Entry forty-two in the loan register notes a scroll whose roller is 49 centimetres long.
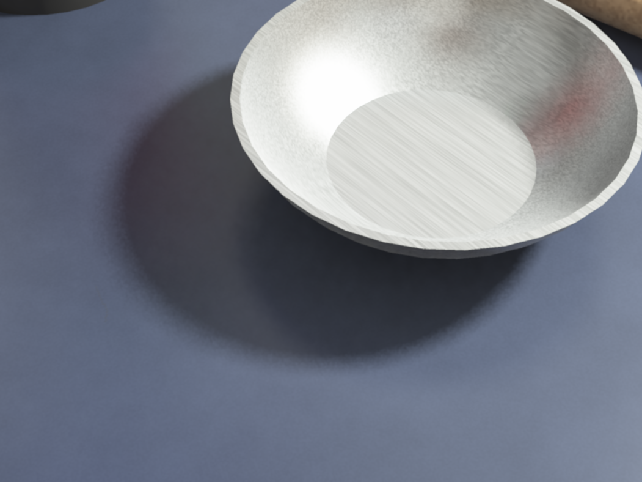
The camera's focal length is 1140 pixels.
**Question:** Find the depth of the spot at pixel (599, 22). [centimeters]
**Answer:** 44.7

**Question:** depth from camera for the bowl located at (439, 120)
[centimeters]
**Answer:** 40.3

